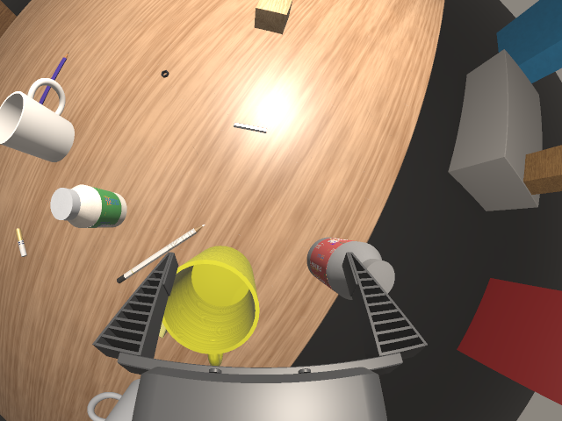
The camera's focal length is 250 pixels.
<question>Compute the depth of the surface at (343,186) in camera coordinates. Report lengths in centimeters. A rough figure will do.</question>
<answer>Around 31 cm.</answer>
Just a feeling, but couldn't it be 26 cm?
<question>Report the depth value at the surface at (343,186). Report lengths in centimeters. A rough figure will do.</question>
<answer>I'd say 31 cm.</answer>
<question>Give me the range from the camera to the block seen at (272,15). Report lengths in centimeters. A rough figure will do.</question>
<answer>The camera is 27 cm from the block seen at (272,15).</answer>
